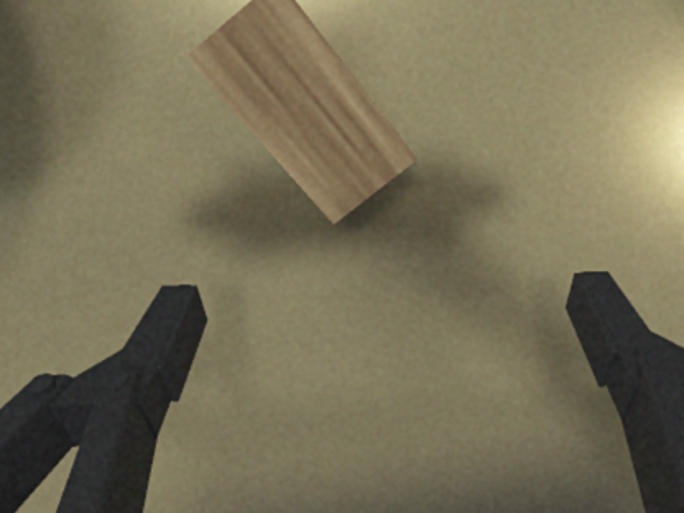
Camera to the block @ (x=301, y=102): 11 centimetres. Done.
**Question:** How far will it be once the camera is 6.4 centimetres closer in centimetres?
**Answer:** 4.6

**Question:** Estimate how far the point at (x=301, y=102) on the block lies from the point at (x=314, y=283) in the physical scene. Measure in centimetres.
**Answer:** 7

